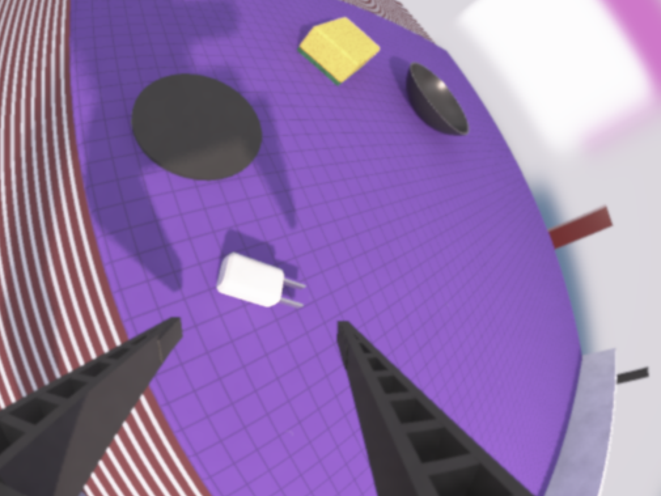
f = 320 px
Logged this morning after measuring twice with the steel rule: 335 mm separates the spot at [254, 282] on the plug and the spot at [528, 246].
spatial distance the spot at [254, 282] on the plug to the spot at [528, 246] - 335 mm
